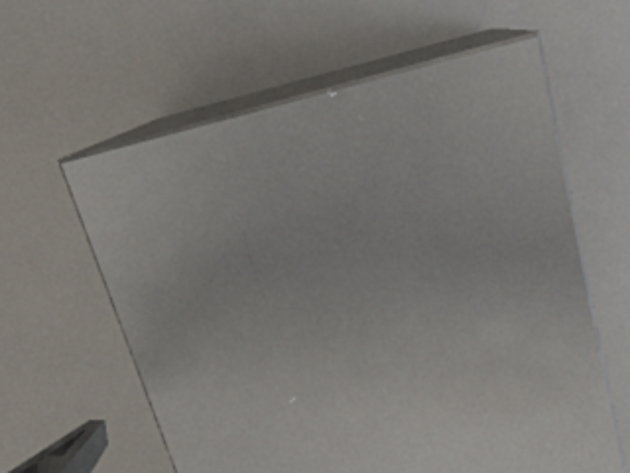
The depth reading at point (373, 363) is 14.8 centimetres.
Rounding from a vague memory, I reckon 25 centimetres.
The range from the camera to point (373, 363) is 14.8 centimetres.
